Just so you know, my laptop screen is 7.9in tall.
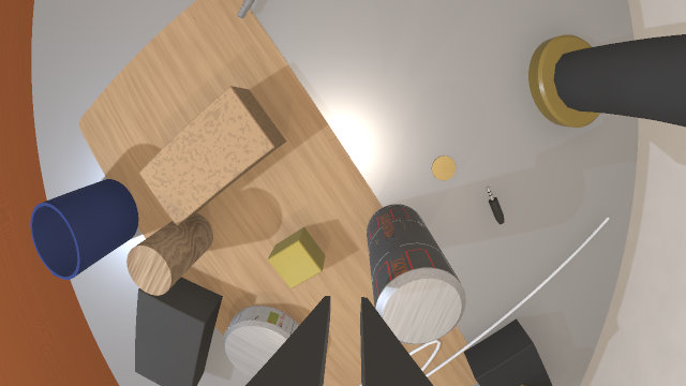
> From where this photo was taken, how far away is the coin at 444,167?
around 11.2in
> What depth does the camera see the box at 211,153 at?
around 9.5in
